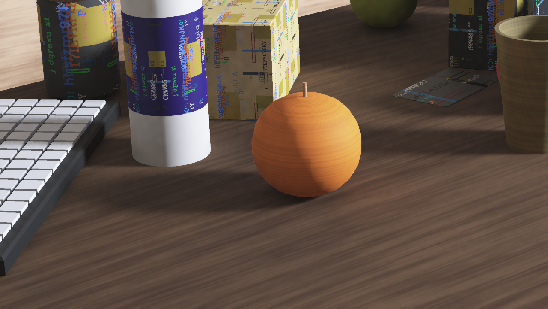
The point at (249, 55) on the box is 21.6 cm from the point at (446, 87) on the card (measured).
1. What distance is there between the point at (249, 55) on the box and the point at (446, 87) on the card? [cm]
21.6 cm
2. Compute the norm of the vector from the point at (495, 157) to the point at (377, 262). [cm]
roughly 23.4 cm
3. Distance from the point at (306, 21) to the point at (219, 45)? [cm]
roughly 34.4 cm
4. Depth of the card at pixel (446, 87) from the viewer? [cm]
roughly 150.2 cm
